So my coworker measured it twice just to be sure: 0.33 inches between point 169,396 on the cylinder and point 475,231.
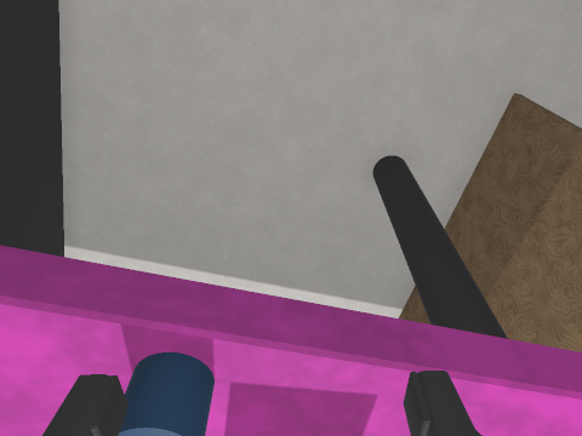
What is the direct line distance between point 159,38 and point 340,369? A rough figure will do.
37 inches
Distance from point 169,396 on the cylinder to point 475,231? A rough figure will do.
Roughly 39 inches. The 0.33 inches figure must have the wrong number or unit.
